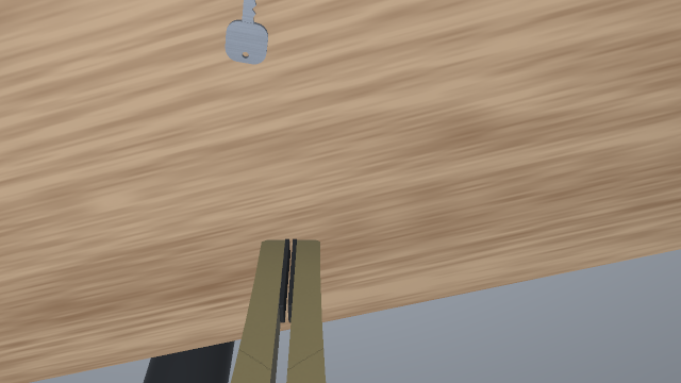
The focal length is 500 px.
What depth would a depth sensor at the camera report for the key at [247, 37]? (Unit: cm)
29.1 cm
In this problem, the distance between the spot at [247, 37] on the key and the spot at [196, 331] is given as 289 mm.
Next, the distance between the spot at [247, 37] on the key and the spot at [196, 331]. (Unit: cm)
28.9 cm
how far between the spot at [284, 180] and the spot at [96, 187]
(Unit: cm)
14 cm
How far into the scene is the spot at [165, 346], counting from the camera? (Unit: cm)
47.8 cm
